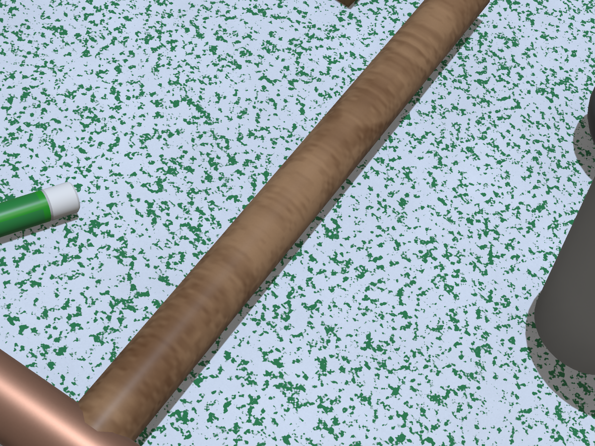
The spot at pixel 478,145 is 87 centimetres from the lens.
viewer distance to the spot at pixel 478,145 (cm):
87
